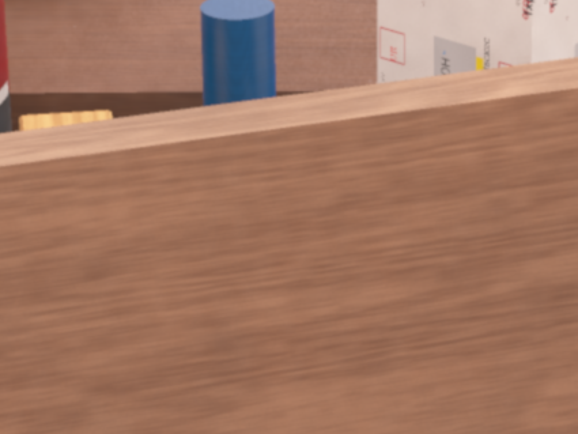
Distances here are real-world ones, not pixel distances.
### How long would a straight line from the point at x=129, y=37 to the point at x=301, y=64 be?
0.081 meters

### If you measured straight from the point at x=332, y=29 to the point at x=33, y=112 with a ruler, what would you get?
0.142 meters

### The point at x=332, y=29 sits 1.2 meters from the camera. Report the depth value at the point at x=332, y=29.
1.2 meters

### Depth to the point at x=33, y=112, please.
1.141 meters

